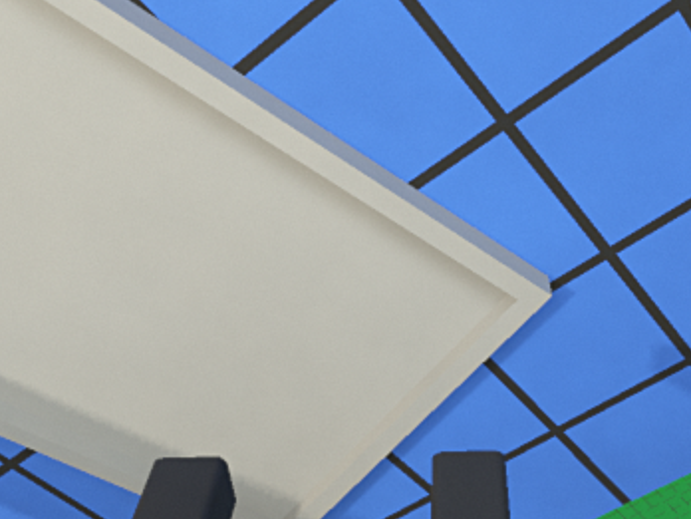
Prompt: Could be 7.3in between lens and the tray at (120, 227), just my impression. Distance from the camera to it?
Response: Maybe 10.1in.

